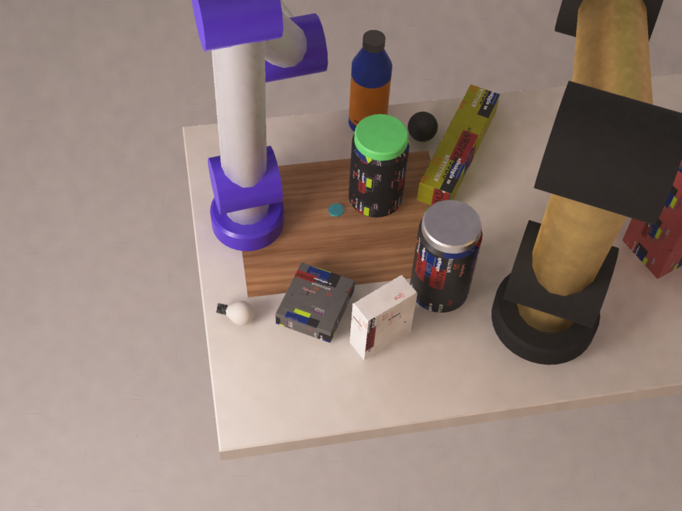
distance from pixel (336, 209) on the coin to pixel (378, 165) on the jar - 12.5 cm.
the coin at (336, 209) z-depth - 141.4 cm.
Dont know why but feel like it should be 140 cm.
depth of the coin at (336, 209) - 141.4 cm.
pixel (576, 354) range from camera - 128.5 cm.
